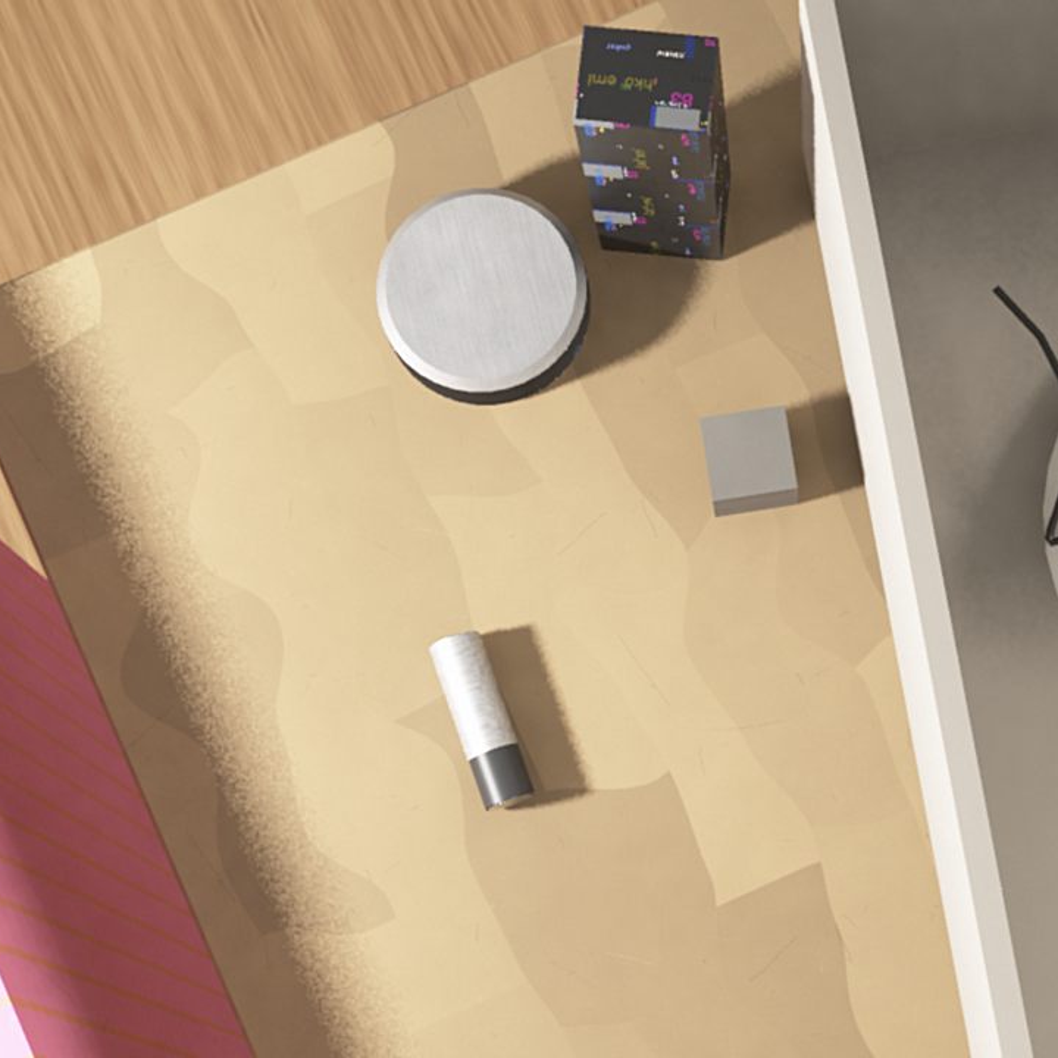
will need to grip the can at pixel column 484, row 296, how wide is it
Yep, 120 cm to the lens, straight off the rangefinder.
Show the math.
Depth = 120.0 cm (given)
Edges: (385, 329), (582, 264)
Span in pixels = sqrt((582 - 385)^2 + (329 - 264)^2) = 207 px
Focal length: about 3830 px
Real span = depth * span in pixels / focal length = 120.0 * 207 / 3830 = 6.5 cm
